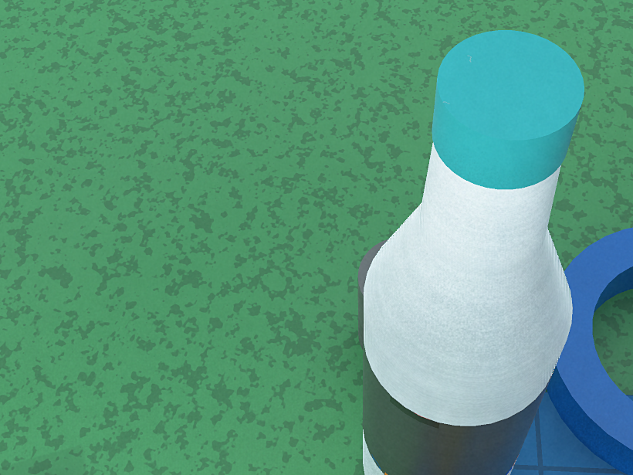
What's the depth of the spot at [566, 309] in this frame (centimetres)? 25.9
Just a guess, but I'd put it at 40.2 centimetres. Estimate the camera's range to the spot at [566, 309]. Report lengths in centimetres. 25.9
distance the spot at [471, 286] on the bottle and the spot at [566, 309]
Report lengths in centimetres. 4.3
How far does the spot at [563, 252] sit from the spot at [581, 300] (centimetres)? 4.6
